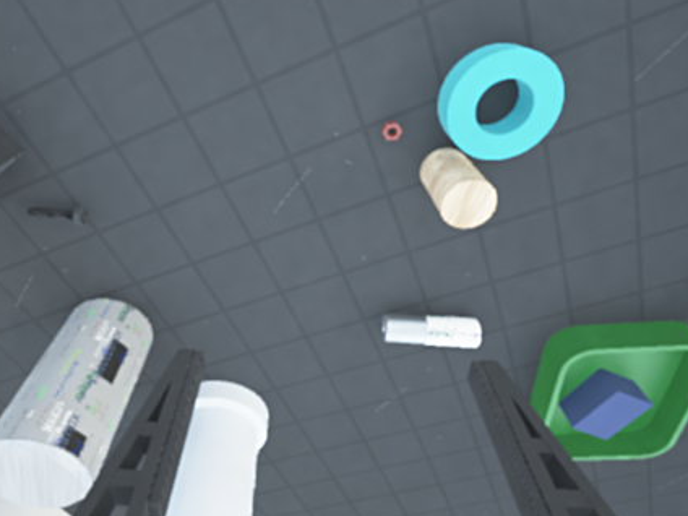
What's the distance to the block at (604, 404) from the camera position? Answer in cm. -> About 38.4cm.
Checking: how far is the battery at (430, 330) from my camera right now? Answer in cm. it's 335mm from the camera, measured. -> 33.5cm.
